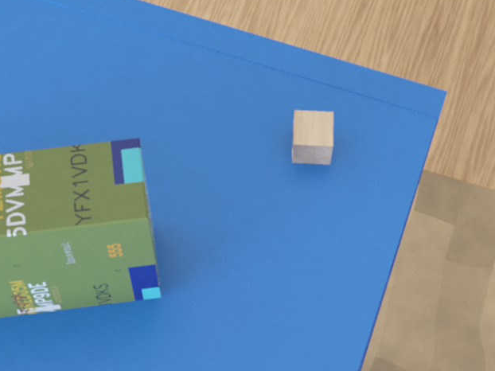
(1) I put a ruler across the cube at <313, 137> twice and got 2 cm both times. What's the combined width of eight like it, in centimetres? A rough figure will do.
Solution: 16
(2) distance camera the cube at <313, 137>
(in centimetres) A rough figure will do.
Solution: 59
